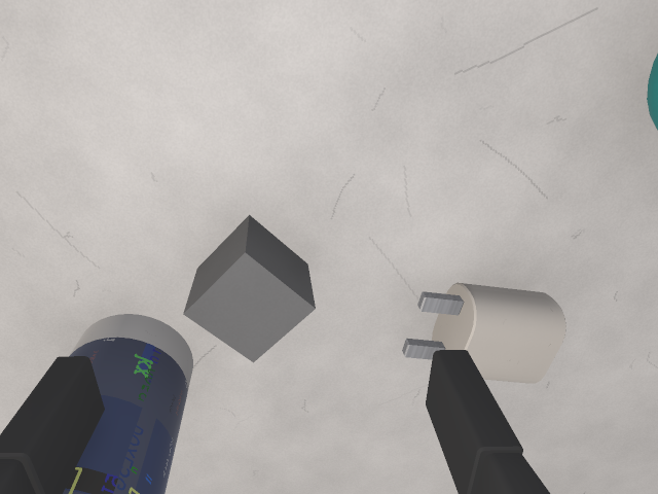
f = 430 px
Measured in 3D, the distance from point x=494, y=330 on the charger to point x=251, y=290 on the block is 3in.
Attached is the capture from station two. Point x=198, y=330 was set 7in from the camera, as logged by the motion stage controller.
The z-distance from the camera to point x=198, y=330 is 7in.
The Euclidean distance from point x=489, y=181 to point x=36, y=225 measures 7in.
